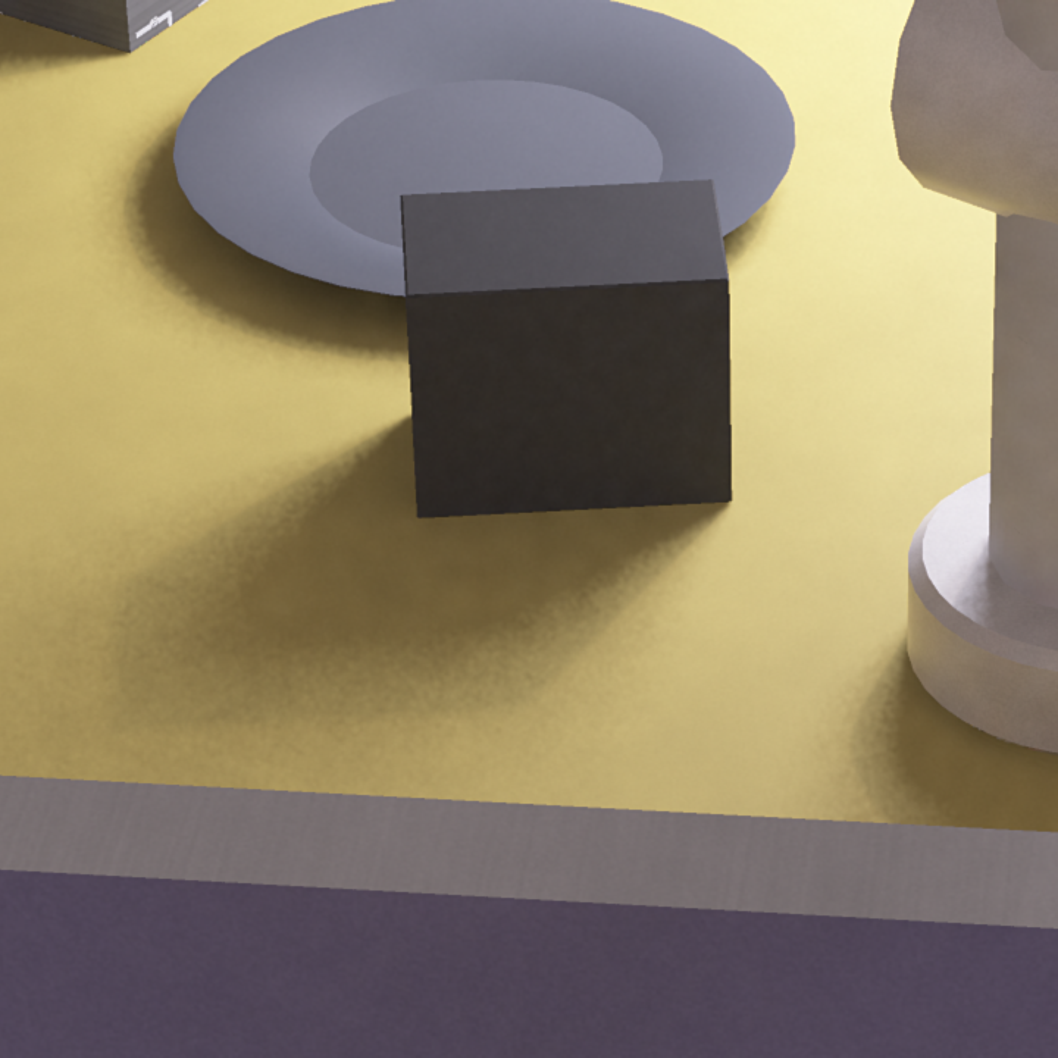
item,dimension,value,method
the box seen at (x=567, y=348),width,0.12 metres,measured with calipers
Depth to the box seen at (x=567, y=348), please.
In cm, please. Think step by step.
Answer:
Actual size = 12.0 cm, as given
Endpoints: (409, 356), (729, 339)
Apparent size = sqrt((729 - 409)^2 + (356 - 339)^2) = 320 px
Focal length ≈ 5100 px
Depth = focal length * actual size / apparent size = 5100 * 12.0 / 320 = 191.2 cm
